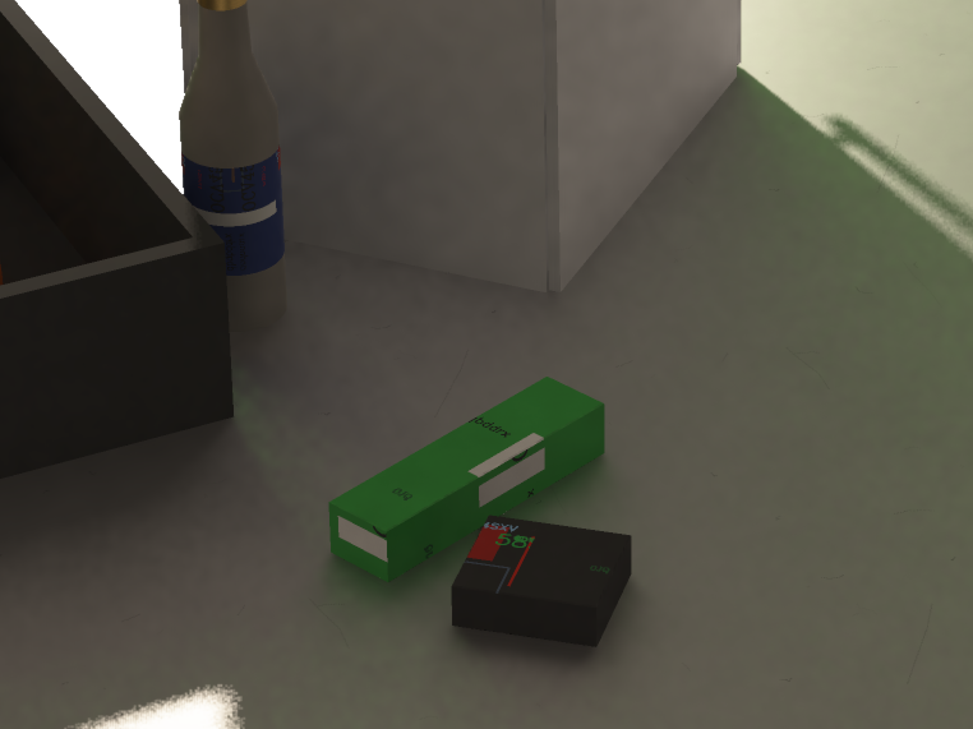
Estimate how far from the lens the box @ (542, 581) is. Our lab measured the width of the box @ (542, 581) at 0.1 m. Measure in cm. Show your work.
Actual size ~ 10.0 cm (as stated)
Endpoints: (461, 569), (622, 592)
Apparent size = sqrt((622 - 461)**2 + (592 - 569)**2) = 163 px
Focal length ~ 4870 px
Distance from the camera = focal length * actual size / apparent size = 4870 * 10.0 / 163 = 298.8 cm
